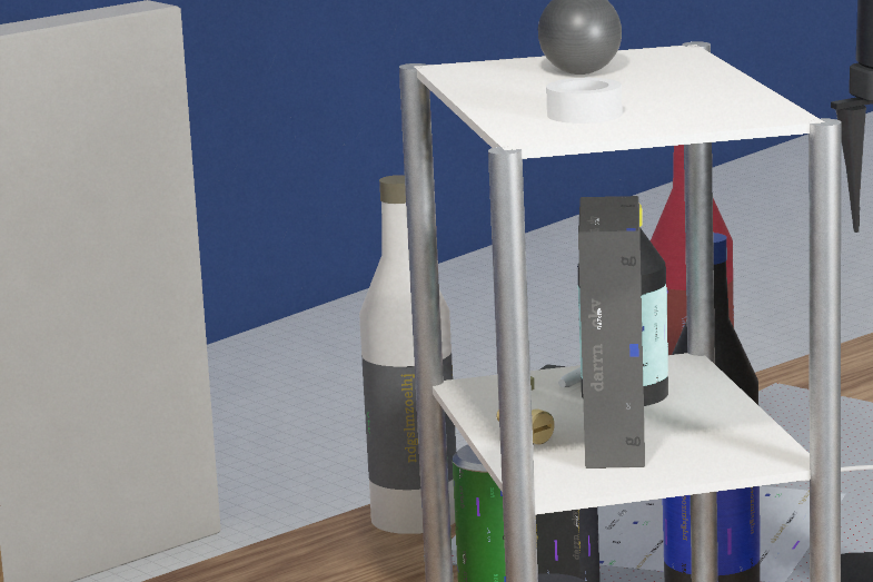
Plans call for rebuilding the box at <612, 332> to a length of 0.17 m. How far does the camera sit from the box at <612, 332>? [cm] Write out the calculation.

Actual span ≈ 17.7 cm
Edge pixels: (608, 197), (614, 468)
Span in the image = √((614 - 608)² + (468 - 197)²) = 271 px
Focal length ≈ 2670 px
Depth = focal length · actual span / span in the image = 2670 · 17.7 / 271 = 174.4 cm
